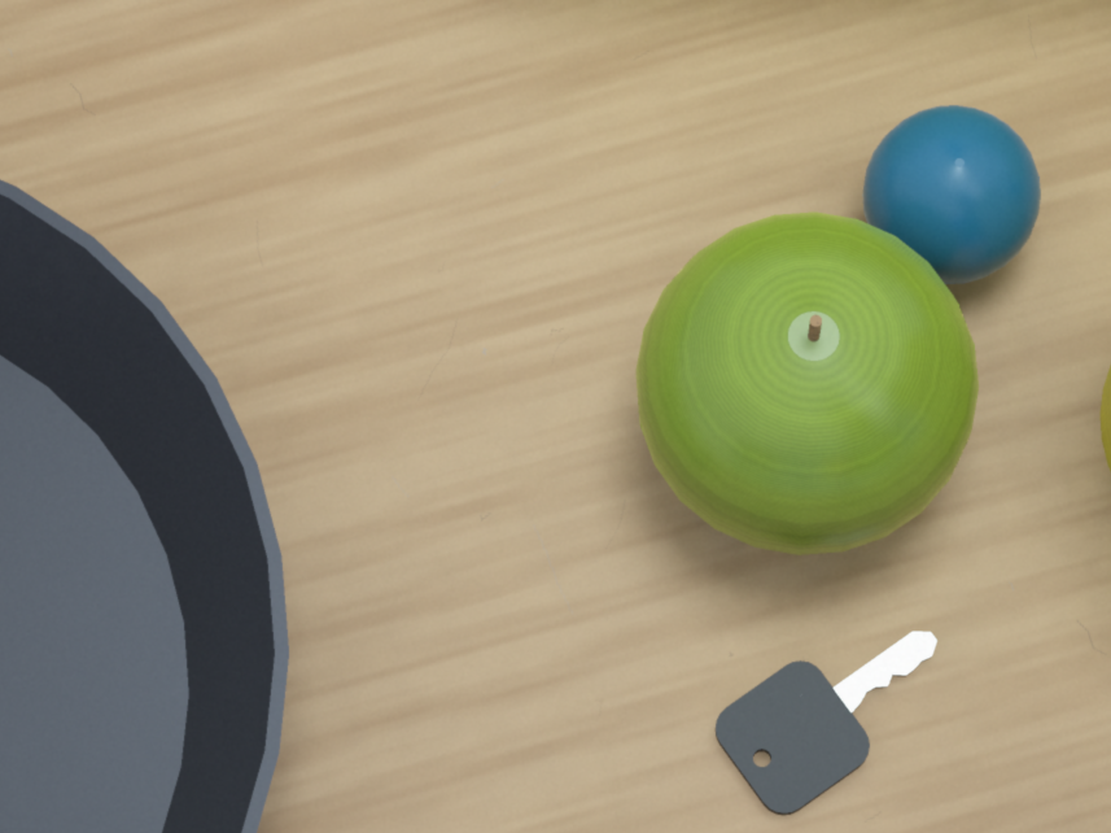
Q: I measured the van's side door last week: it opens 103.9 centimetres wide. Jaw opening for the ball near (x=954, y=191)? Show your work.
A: Depth ~ 68.0 cm
Edges: (887, 134), (1024, 241)
Size in the image = sqrt((1024 - 887)**2 + (241 - 134)**2) = 174 px
Focal length ~ 3080 px
True size = depth * size in the image / focal length = 68.0 * 174 / 3080 = 3.8 cm
